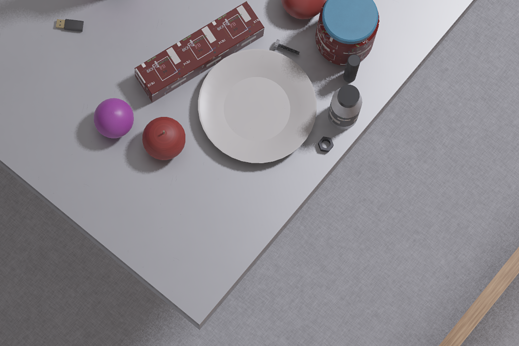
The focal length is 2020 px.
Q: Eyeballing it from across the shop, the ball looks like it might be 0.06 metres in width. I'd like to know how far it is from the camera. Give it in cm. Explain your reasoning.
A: Real span ≈ 5.6 cm
Edge pixels: (93, 118), (133, 118)
Span in the image = 133 - 93 = 40 px
Depth = focal length × real span / span in the image = 2020 × 5.6 / 40 = 282.8 cm
